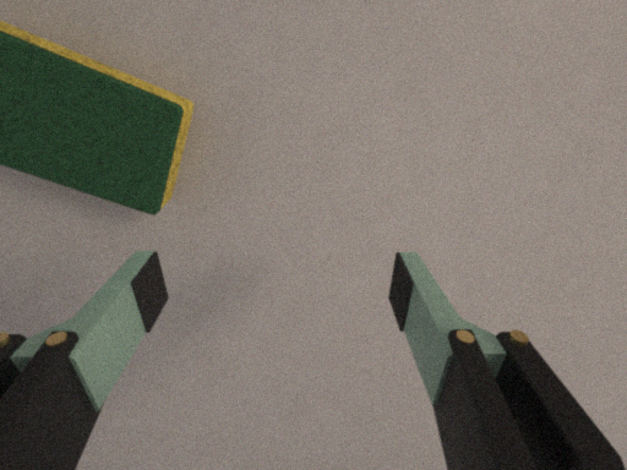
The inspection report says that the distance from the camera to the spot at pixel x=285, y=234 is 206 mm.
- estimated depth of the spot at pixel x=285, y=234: 206 mm
